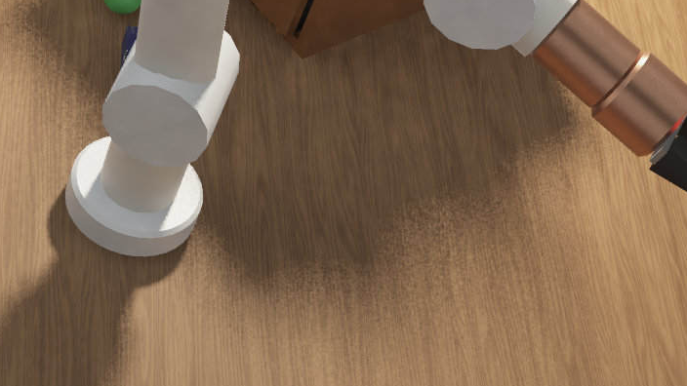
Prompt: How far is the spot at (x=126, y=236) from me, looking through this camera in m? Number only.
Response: 1.63

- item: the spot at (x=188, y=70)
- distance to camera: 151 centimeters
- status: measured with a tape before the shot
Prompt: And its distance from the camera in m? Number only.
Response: 1.51

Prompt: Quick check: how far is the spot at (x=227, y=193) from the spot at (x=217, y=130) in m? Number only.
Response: 0.08

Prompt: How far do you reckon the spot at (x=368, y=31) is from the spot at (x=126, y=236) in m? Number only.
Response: 0.44

